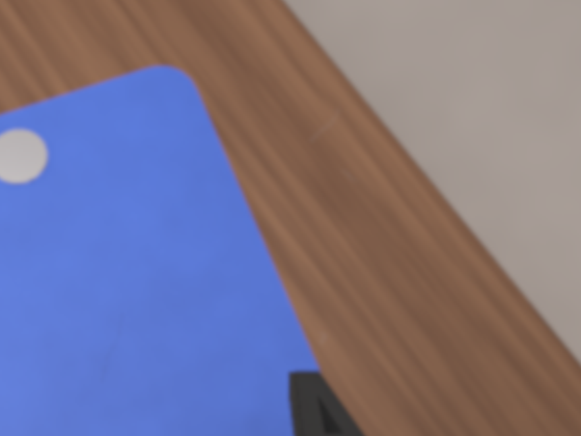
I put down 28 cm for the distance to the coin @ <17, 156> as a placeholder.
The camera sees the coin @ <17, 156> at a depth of 35 cm.
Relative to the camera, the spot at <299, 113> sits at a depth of 38 cm.
